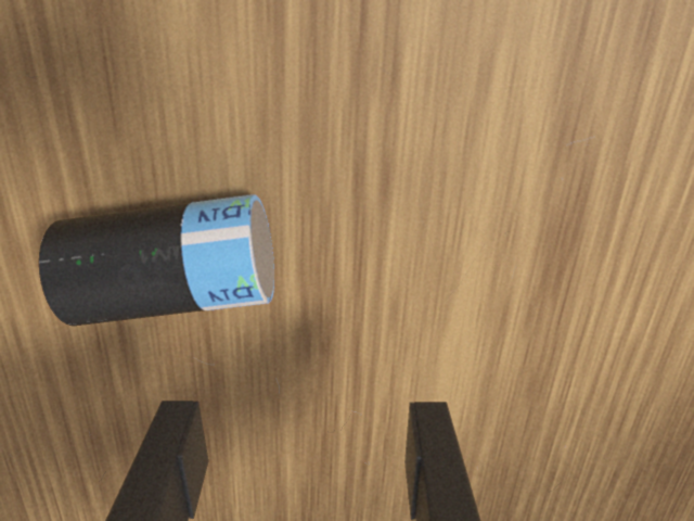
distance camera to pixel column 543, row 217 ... 19 cm
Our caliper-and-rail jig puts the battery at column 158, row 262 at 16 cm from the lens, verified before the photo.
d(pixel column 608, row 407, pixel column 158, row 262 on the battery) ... 18 cm
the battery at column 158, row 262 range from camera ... 16 cm
